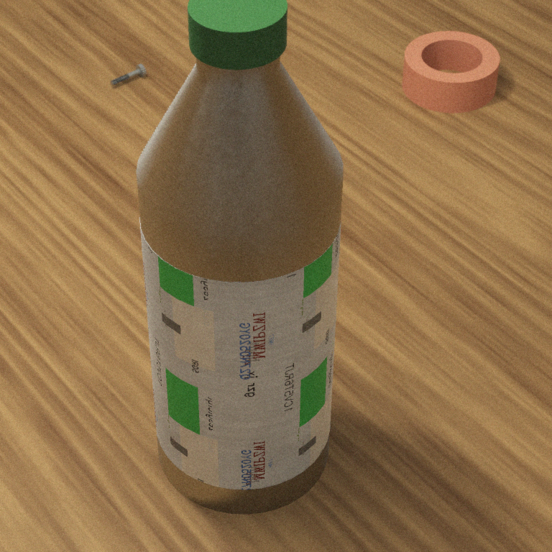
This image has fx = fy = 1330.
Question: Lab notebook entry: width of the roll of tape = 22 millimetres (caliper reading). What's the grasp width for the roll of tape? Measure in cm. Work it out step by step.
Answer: True size = 2.2 cm (given)
So the width is 2.2 cm.
